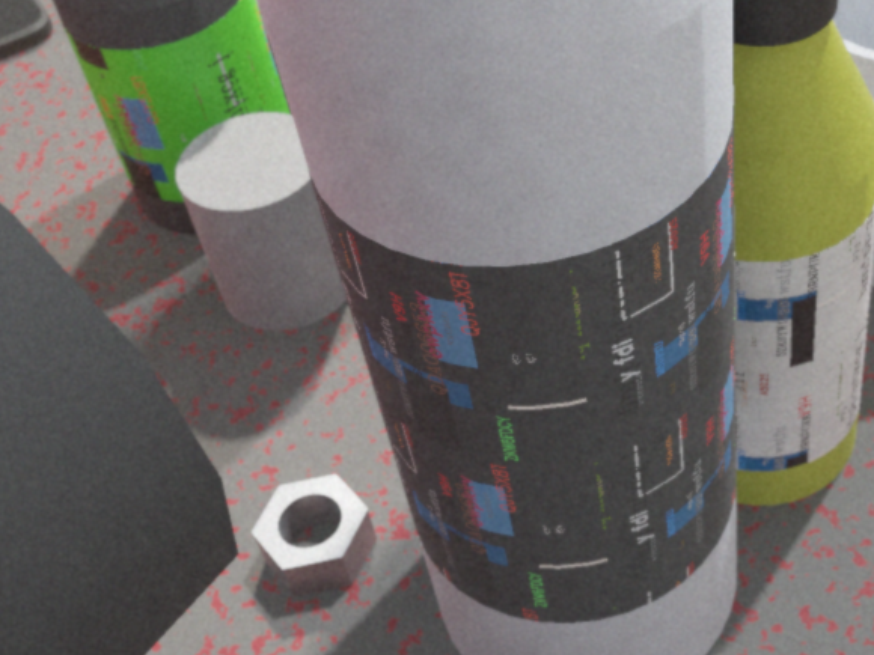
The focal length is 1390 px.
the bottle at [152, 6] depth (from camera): 392mm
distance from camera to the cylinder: 390mm
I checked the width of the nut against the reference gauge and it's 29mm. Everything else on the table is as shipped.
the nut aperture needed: 29mm
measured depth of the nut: 379mm
